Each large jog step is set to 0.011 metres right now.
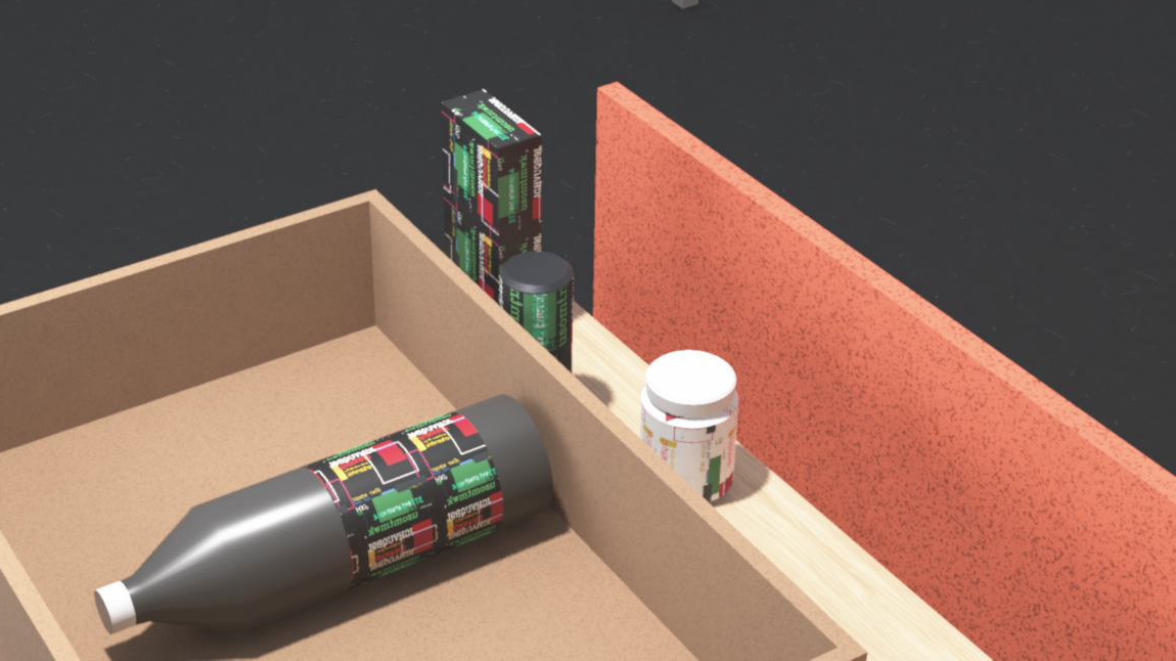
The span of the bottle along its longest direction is 0.3 metres.
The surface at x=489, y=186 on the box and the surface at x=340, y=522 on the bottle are 0.3 metres apart.
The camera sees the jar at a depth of 1.5 metres.
